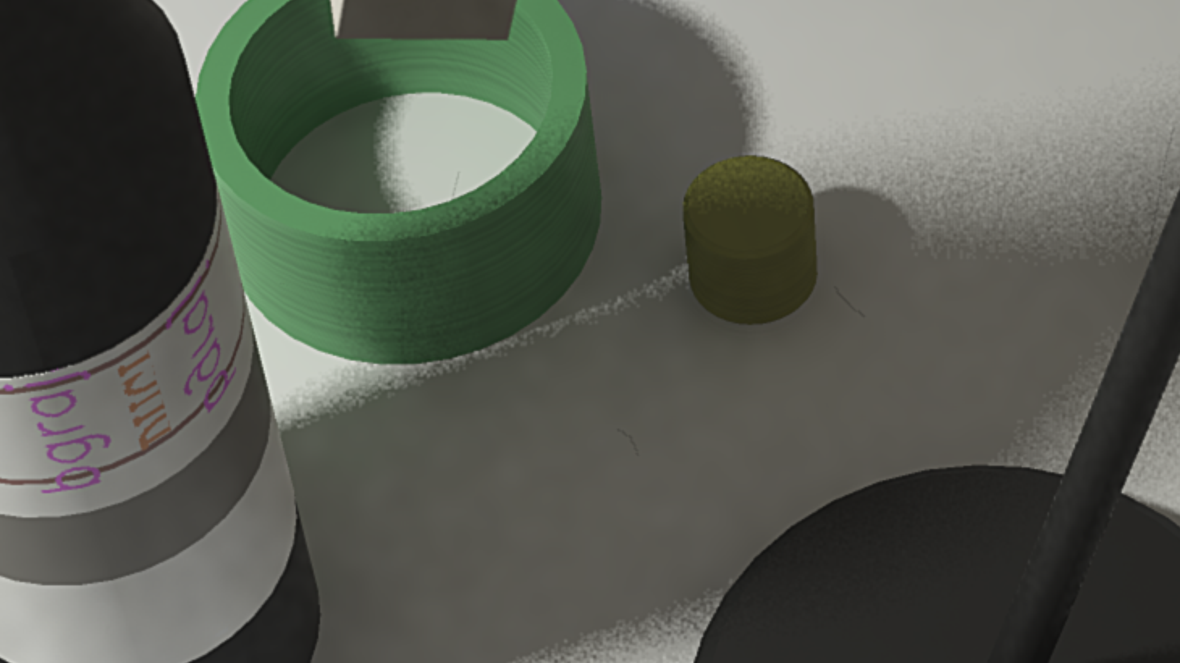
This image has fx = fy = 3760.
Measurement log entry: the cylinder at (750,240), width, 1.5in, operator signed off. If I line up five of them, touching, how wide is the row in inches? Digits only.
7.5

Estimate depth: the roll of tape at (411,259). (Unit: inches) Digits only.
42.7

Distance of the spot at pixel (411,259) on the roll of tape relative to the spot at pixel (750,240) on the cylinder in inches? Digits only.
3.9

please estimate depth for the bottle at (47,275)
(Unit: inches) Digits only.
34

